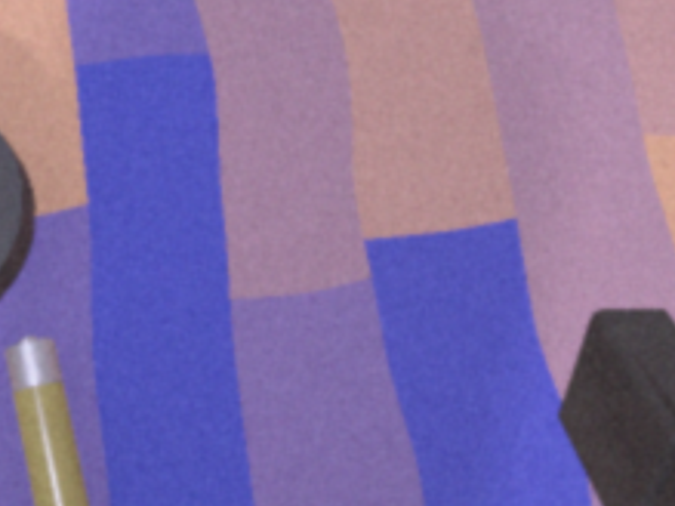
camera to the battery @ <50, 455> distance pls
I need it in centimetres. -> 17.3
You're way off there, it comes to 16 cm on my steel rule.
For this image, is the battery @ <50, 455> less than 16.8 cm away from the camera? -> yes
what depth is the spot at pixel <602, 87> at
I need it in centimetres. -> 19.6
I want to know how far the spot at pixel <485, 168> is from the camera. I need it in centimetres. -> 19
